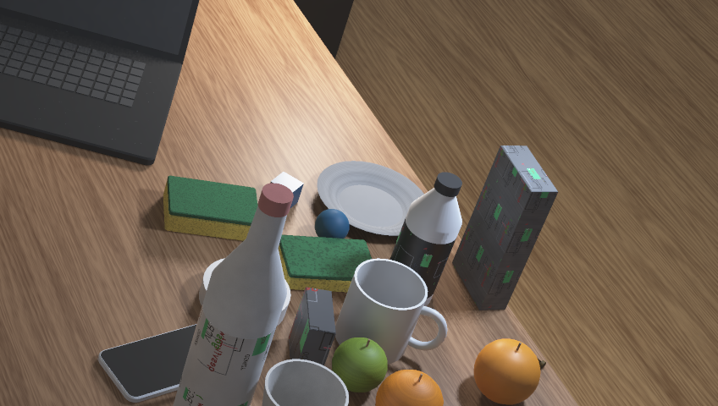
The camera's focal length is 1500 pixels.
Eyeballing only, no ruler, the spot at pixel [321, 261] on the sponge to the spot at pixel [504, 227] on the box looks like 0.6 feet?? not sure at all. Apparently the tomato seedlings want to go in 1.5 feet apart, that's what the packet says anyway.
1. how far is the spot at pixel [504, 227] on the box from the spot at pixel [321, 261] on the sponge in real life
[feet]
0.7
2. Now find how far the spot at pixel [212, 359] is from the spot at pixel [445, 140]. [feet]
6.8
